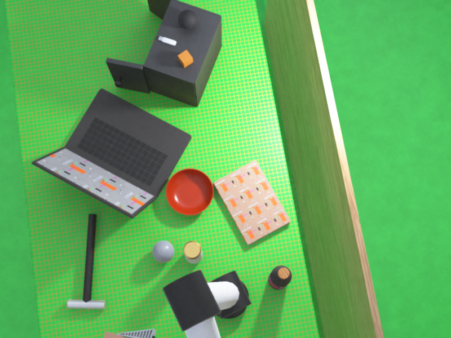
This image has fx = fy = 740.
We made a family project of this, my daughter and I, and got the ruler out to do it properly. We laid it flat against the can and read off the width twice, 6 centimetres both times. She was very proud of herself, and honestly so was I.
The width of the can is 6 centimetres.
